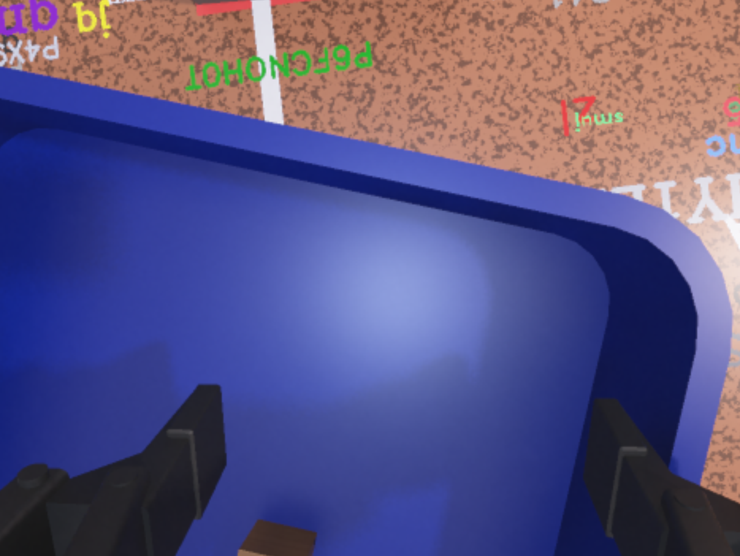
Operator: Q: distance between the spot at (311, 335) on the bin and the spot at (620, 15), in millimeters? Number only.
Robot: 133
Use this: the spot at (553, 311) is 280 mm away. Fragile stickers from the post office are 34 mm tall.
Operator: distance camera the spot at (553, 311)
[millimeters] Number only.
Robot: 280
